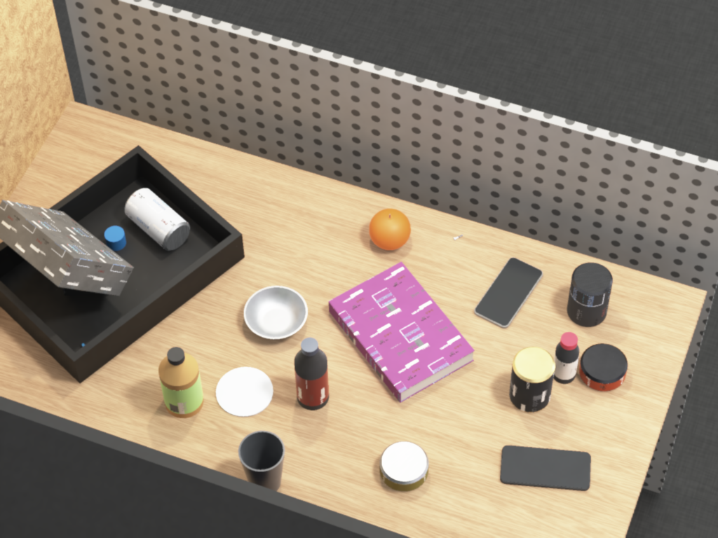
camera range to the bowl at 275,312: 10.7 ft.
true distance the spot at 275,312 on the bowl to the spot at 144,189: 1.2 ft.
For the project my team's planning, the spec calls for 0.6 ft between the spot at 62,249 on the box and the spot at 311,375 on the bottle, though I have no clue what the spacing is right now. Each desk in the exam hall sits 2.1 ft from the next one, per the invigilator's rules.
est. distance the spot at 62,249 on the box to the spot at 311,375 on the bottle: 1.6 ft.
